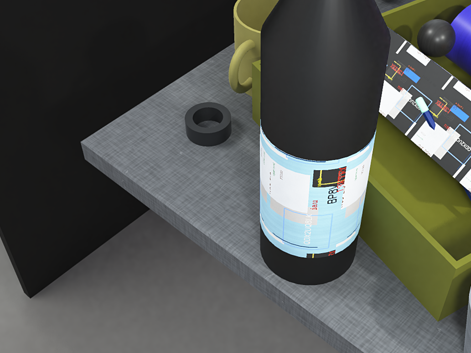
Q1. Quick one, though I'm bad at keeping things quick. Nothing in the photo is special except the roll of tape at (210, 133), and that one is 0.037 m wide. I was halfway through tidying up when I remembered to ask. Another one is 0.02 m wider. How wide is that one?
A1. 0.057 m

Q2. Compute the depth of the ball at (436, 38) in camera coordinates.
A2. about 0.57 m

